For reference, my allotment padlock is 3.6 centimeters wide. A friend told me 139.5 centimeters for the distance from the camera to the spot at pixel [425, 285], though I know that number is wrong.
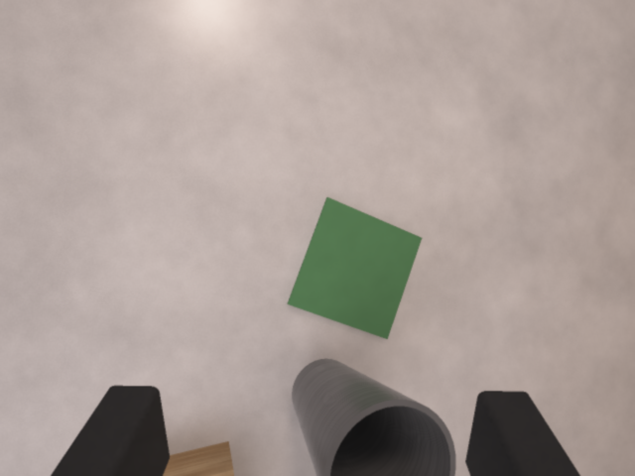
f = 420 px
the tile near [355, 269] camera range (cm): 30.4
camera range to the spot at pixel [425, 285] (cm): 32.2
